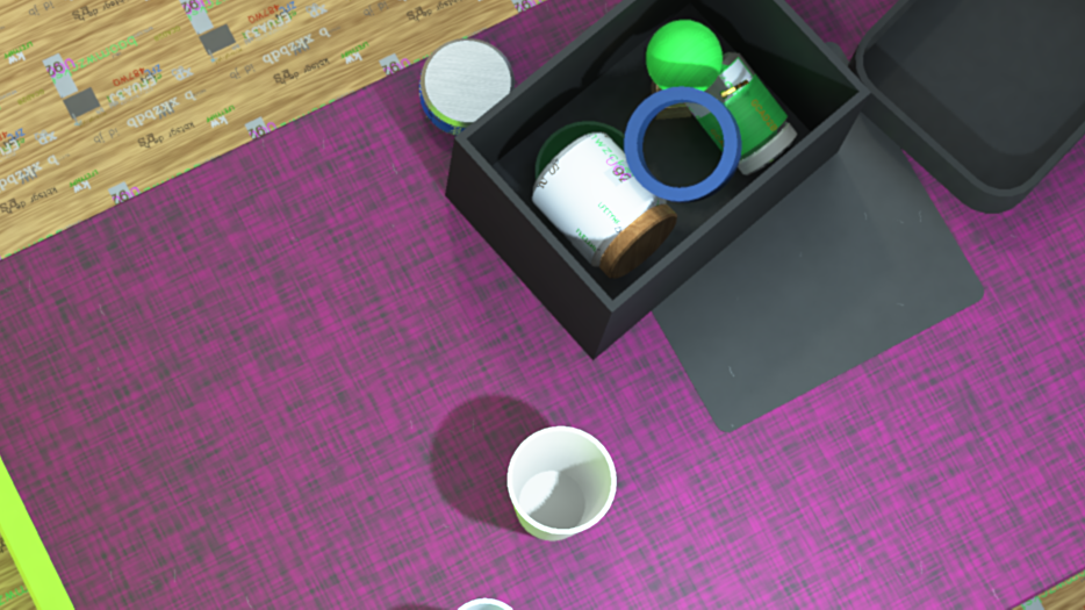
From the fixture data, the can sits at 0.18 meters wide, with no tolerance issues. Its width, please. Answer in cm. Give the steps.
Actual size = 18.0 cm (as stated)
There's nothing to calculate: the width is 18.0 cm.
